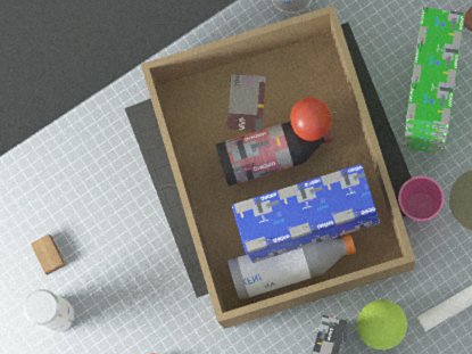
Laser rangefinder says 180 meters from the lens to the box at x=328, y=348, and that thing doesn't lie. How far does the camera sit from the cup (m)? 2.74 meters
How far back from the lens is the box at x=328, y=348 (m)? That 180 meters doesn't fit this picture. I'd estimate 2.54 meters.
